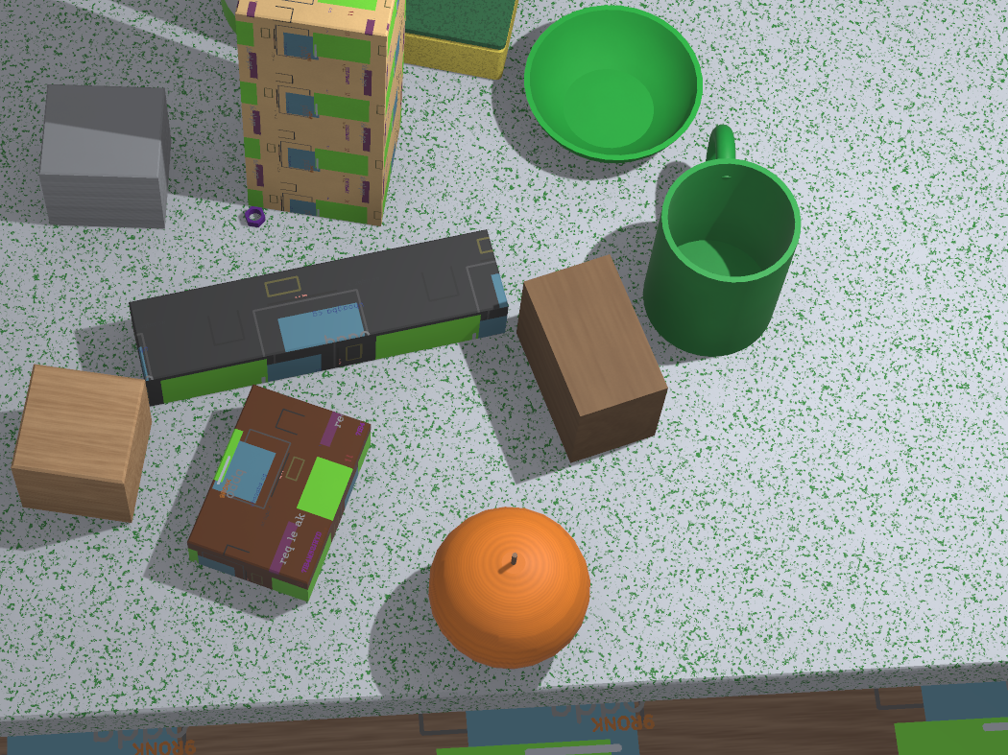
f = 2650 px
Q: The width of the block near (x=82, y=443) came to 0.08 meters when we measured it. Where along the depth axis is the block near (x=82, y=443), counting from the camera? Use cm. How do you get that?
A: Actual span = 8.0 cm (your figure)
Opposite edges: (18, 434), (145, 452)
Apparent span = sqrt((145 - 18)**2 + (452 - 434)**2) = 128 px
Depth = focal length * actual span / apparent span = 2650 * 8.0 / 128 = 165.6 cm
